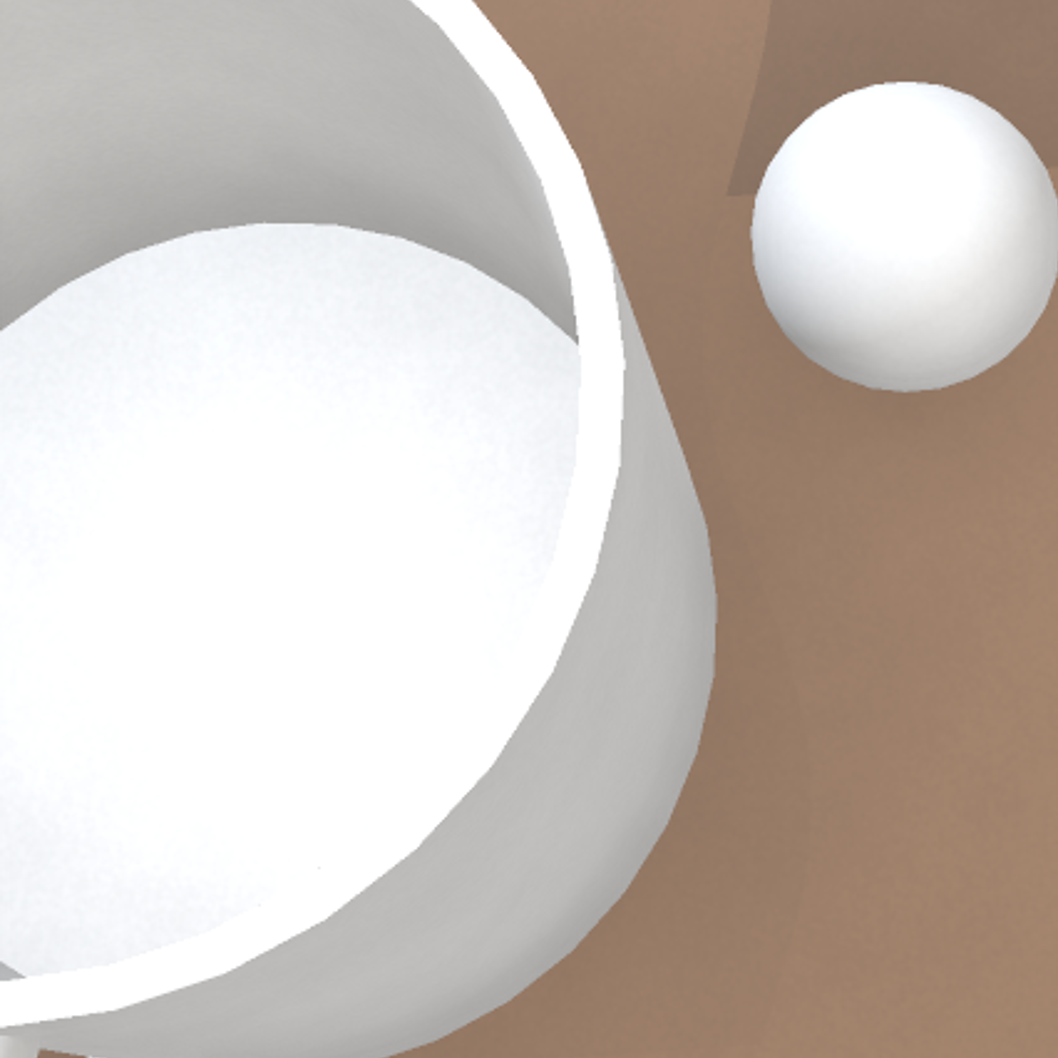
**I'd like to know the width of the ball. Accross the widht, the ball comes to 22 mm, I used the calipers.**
22 mm.

